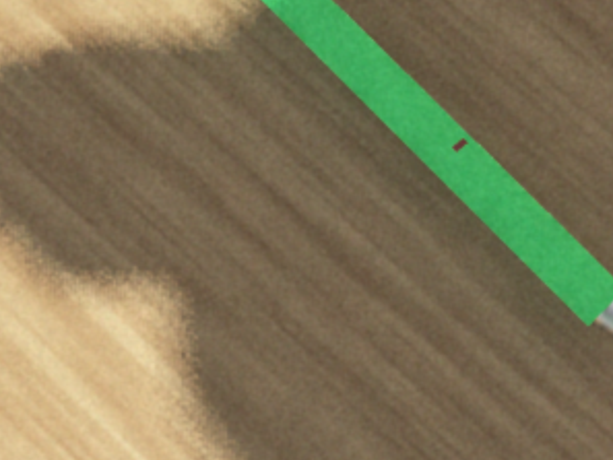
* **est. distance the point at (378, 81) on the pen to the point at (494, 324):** 0.05 m.
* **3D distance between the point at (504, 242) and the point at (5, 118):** 0.09 m.
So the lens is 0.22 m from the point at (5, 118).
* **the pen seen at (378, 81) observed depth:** 0.2 m.
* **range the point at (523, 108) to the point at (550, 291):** 0.03 m.
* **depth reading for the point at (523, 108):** 0.21 m.
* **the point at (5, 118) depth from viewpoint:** 0.22 m.
